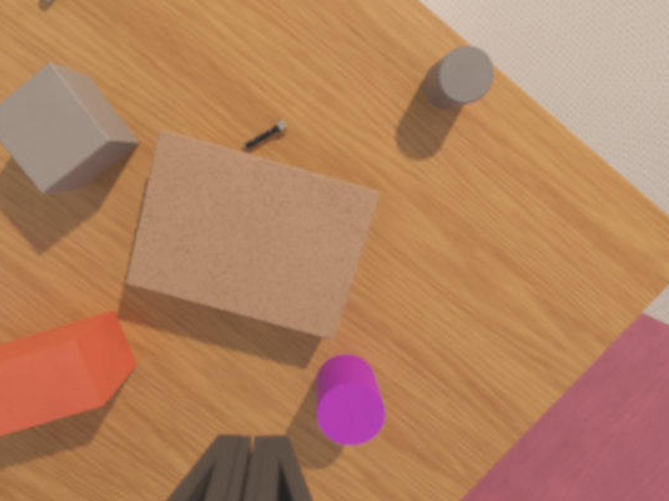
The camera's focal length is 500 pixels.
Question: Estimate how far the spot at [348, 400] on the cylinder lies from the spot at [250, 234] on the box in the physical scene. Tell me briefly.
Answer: Estimated: 11.4 cm.

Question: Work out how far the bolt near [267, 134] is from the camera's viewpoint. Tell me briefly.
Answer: That's 30.2 cm.

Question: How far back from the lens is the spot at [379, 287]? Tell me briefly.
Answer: The spot at [379, 287] sits about 33 cm away.

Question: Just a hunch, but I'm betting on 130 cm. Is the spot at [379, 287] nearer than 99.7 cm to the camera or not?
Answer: yes

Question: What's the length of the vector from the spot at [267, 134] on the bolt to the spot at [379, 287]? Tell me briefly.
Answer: 12.2 cm

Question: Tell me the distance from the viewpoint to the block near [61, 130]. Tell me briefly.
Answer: Close to 25.4 cm.

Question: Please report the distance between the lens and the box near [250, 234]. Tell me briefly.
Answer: Estimated at 28.3 cm.

